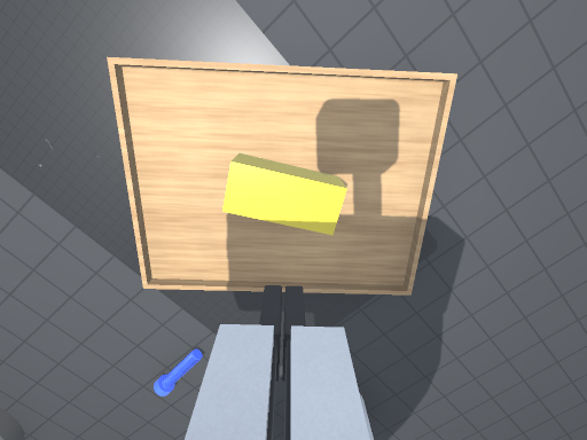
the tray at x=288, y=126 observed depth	9 inches
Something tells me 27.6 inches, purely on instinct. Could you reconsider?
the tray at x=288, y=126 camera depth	9 inches
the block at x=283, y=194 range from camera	8.2 inches
